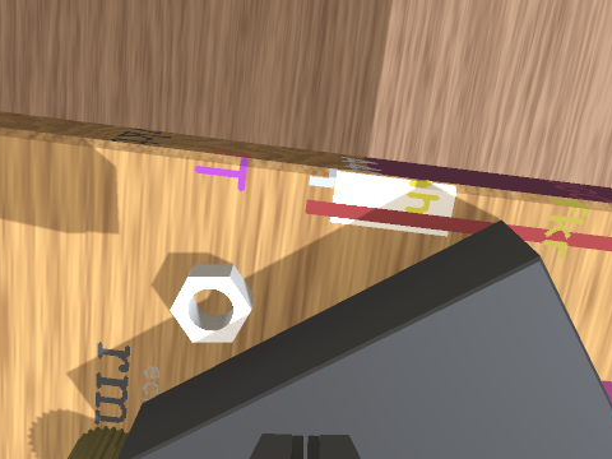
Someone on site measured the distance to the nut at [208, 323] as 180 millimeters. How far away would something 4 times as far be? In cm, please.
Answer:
72 cm.
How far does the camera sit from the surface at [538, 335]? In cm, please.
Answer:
15.2 cm.
